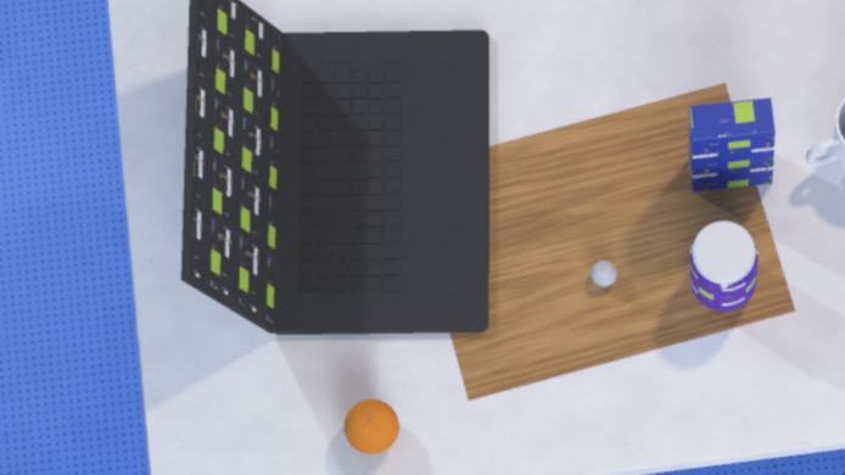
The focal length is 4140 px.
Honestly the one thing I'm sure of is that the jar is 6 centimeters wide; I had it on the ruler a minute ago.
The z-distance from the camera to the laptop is 391 centimeters.
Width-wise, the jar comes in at 6 centimeters.
